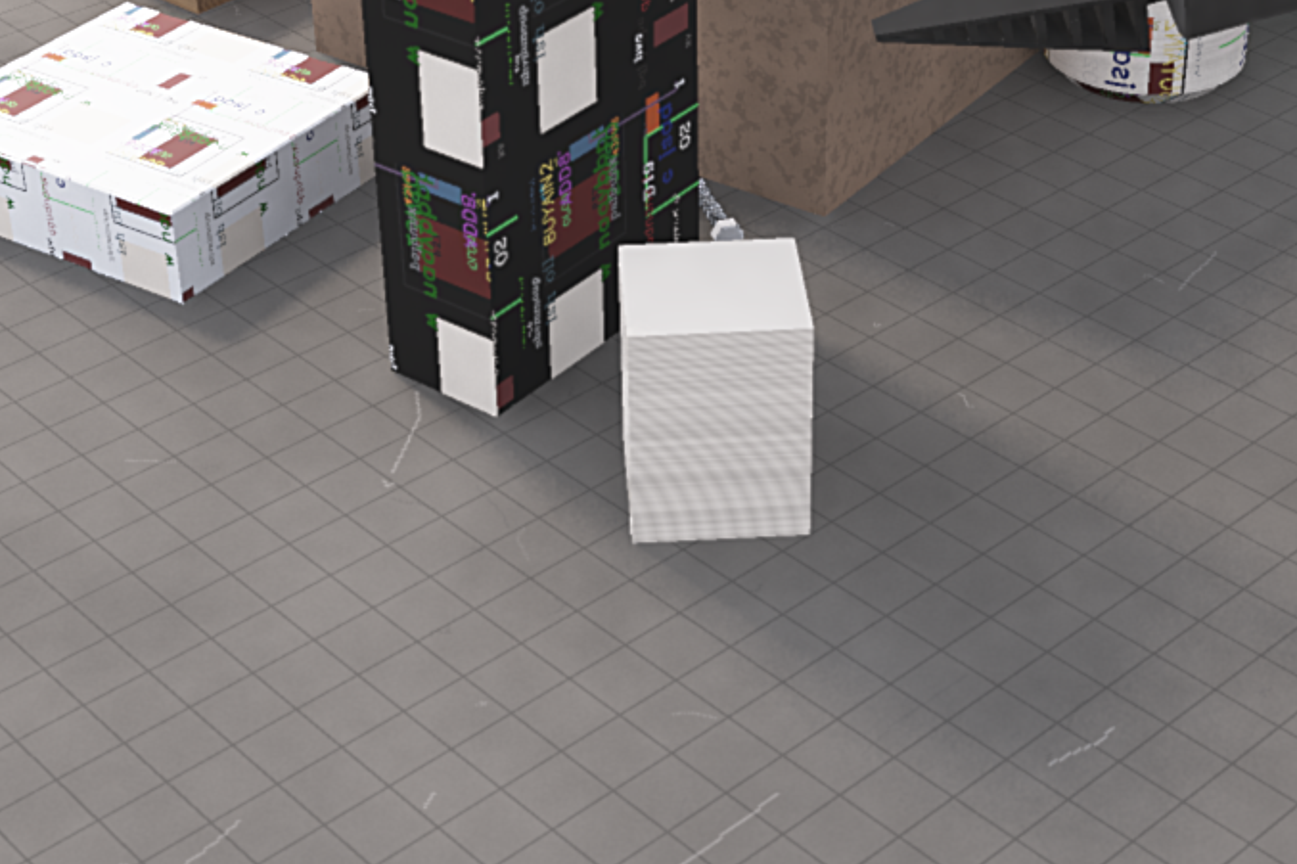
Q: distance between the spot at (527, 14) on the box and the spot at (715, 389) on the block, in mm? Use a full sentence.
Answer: Measured in 3D, the distance from the spot at (527, 14) on the box to the spot at (715, 389) on the block is 103 mm.
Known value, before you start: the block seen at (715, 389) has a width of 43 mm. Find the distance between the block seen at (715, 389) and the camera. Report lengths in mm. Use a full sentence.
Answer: The camera is separated from the block seen at (715, 389) by 572 mm.
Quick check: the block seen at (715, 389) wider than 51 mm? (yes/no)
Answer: no
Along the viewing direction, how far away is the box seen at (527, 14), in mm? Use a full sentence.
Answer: Seen from the camera, the box seen at (527, 14) lies at a depth of 599 mm.
